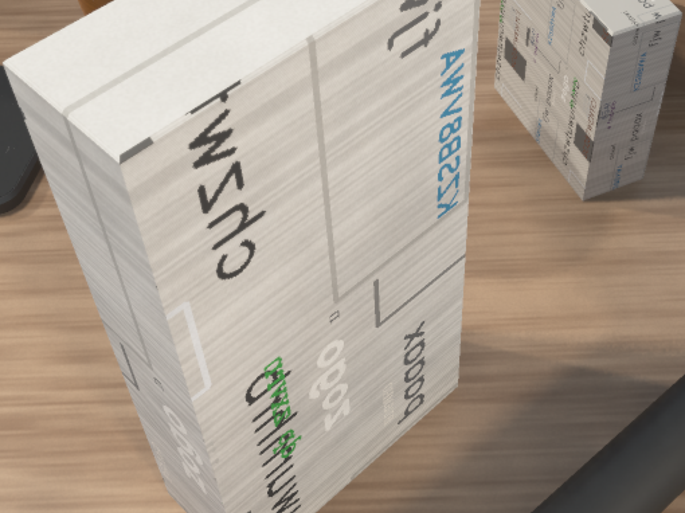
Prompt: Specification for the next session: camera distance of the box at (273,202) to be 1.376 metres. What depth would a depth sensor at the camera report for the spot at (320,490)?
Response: It's 0.32 metres away.

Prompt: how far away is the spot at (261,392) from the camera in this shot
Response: 0.261 metres, roughly.

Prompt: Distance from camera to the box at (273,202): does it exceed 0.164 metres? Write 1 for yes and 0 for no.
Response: 1

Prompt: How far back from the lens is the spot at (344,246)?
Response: About 0.25 metres.

